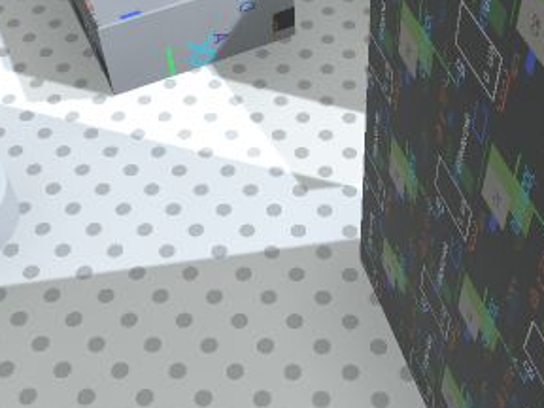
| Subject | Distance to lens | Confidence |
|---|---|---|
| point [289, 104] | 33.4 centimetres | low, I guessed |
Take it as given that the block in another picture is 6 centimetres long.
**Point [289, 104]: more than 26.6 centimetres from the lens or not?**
Yes

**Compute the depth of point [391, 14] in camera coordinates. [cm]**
23.2 centimetres from the camera.

